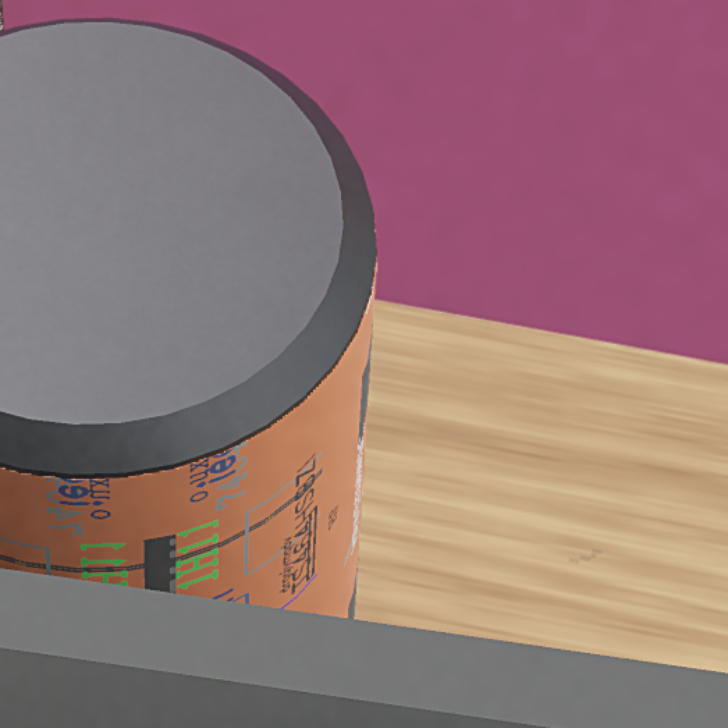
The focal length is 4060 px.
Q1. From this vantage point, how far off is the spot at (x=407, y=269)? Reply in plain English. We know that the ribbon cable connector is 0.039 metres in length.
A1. Estimated at 0.995 metres.

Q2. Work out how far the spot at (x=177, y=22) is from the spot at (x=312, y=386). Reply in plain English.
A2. 0.485 metres

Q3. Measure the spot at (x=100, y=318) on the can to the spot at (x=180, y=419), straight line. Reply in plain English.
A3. Around 0.016 metres.

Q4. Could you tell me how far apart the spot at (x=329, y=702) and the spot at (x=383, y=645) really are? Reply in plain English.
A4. Approximately 0.008 metres.

